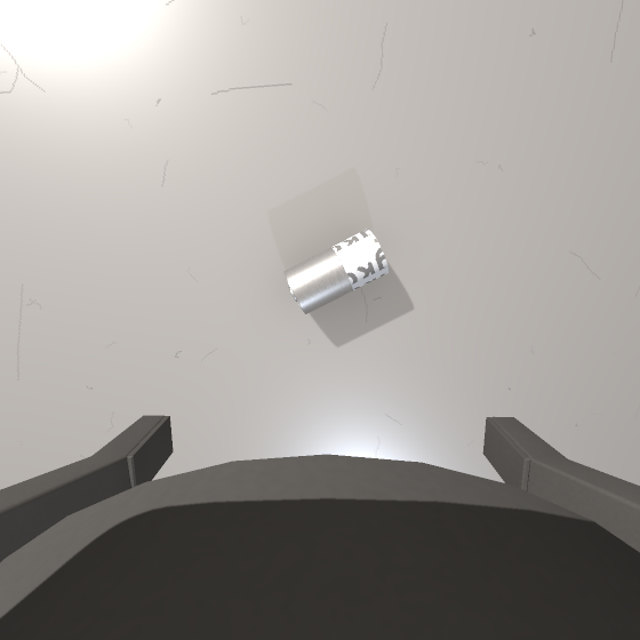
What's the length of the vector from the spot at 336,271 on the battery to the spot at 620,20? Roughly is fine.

Just about 8 inches.

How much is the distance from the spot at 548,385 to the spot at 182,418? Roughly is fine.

Around 9 inches.

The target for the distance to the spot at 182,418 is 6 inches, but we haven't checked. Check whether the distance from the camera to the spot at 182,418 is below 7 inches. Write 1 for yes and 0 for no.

0

